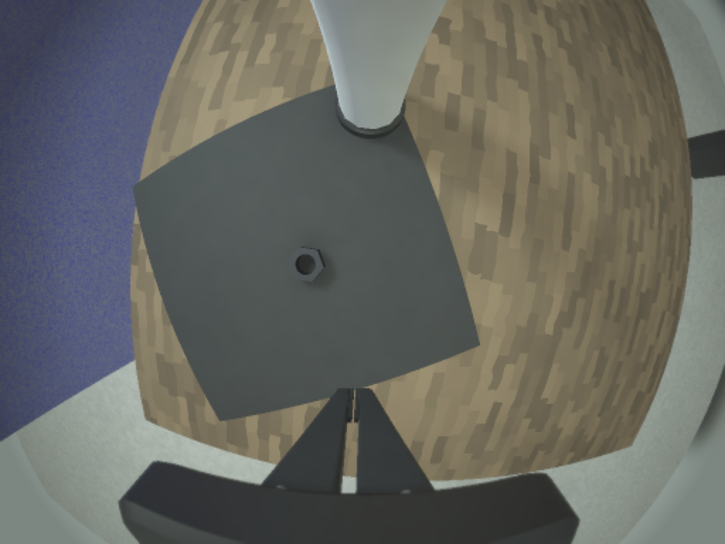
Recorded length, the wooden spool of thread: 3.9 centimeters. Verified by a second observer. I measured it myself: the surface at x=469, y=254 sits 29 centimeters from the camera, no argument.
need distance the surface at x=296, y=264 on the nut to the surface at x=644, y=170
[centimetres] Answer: Straight line: 52.7 centimeters.
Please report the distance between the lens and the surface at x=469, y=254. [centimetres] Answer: Depth: 29 centimeters.
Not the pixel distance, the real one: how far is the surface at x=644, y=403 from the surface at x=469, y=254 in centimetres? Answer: I get 50.7 centimeters.
